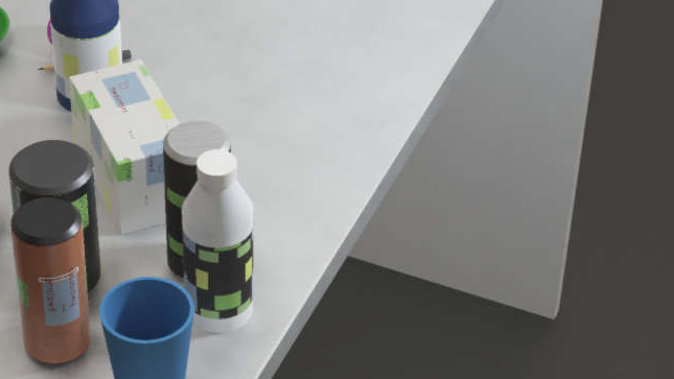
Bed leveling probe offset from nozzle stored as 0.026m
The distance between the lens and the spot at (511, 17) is 2.5m.
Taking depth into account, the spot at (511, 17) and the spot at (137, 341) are 1.1m apart.
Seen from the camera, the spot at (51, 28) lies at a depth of 1.8m.
